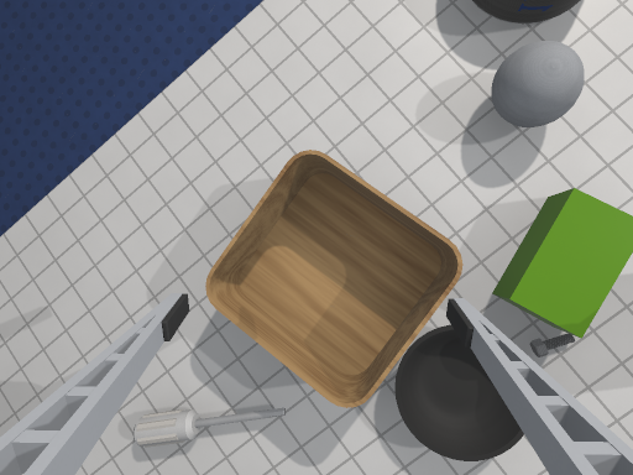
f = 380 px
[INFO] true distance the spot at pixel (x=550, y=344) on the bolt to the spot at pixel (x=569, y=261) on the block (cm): 5.6
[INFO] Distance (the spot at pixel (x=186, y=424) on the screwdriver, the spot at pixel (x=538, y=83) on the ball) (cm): 29.3
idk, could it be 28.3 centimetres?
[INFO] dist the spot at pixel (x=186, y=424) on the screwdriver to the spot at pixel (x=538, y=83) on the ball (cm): 29.3
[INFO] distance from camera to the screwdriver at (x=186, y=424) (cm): 24.7
